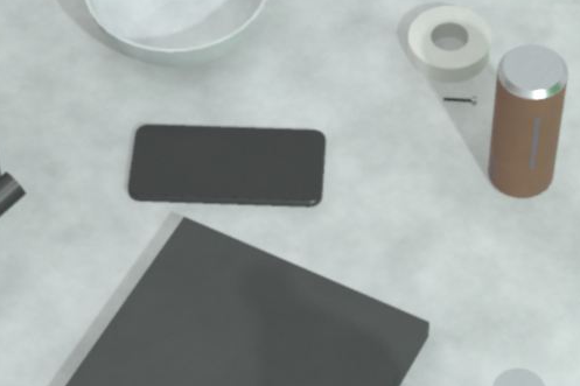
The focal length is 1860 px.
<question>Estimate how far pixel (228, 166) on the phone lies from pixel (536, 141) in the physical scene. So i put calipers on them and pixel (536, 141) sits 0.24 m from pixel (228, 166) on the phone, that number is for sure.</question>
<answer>0.24 m.</answer>
